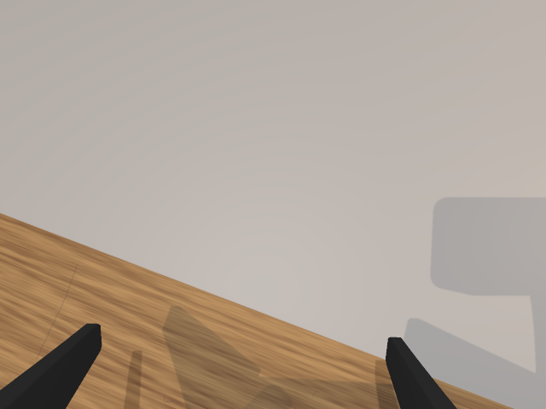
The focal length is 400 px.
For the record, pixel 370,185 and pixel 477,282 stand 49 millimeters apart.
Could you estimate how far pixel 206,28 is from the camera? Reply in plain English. That's 179 millimeters.
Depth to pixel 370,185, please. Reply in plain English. The depth is 149 millimeters.
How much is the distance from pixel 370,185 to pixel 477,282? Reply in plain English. I get 49 millimeters.
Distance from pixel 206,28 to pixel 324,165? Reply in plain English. I get 86 millimeters.
